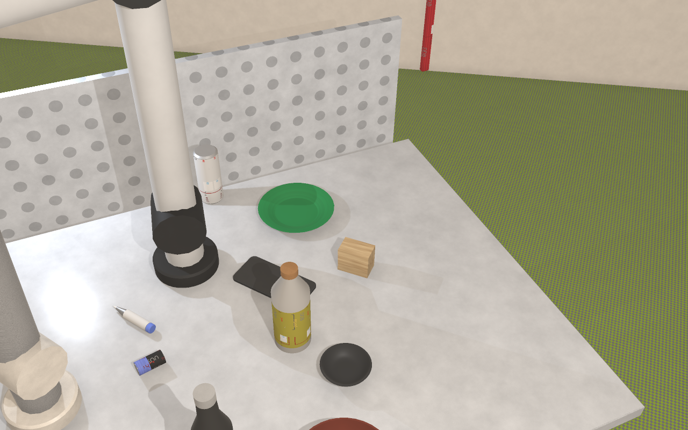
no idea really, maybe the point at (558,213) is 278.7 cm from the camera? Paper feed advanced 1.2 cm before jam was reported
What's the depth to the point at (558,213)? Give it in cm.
295.9
